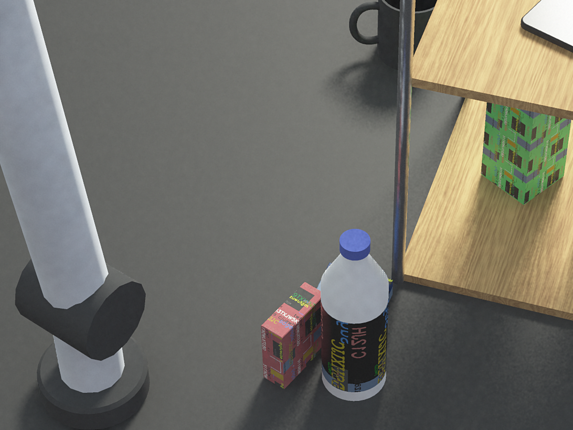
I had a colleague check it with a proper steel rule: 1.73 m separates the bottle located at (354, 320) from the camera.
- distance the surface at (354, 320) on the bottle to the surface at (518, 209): 0.34 m
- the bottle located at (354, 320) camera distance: 1.73 m
